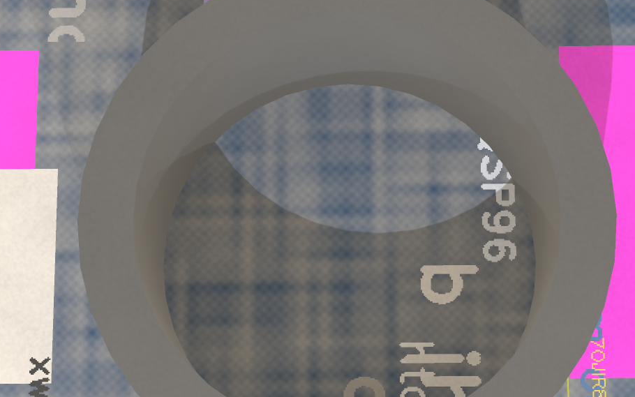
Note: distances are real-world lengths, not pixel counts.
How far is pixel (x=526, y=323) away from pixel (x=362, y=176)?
45mm
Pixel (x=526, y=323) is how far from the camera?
356mm
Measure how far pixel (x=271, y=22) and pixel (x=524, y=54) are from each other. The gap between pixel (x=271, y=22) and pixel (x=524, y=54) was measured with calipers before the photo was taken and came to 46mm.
46mm
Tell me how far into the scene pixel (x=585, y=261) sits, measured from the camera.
308mm
